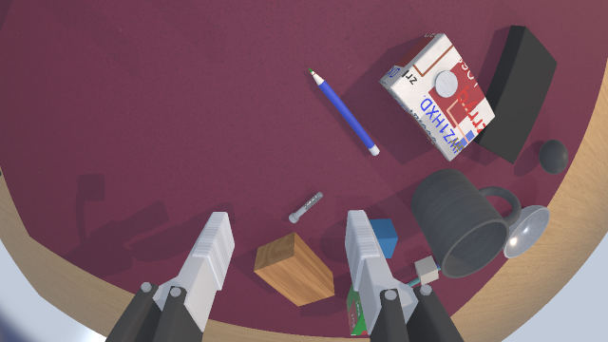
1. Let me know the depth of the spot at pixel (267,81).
18.2 centimeters
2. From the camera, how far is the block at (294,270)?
23.8 centimeters
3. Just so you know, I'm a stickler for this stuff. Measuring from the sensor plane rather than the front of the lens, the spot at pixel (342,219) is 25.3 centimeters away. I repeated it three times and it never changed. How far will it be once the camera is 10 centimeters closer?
15.3 centimeters
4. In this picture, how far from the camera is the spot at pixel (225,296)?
33.3 centimeters
